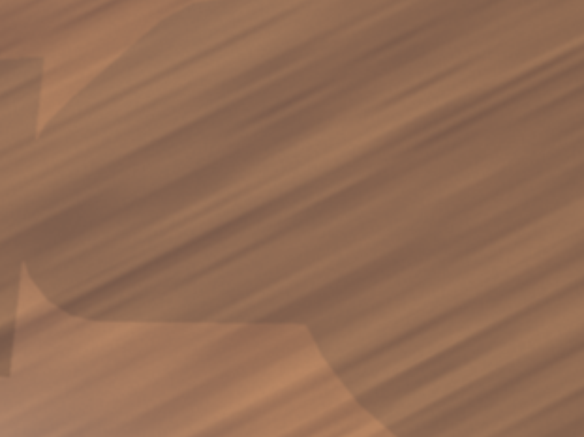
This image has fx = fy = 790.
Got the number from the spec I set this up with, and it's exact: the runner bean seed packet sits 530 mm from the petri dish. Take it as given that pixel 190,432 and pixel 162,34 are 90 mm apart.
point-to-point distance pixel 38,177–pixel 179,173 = 32 mm
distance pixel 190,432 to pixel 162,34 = 90 mm
